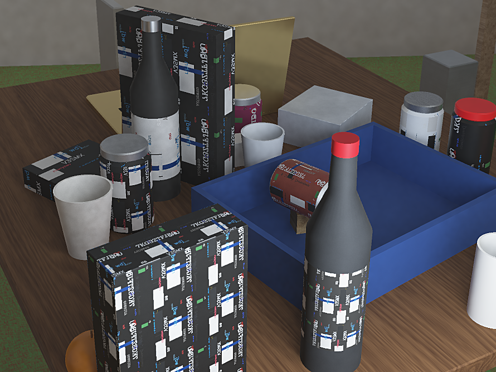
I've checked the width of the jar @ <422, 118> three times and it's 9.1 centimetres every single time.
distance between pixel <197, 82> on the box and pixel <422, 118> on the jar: 50.3 centimetres
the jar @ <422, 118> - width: 9.1 centimetres
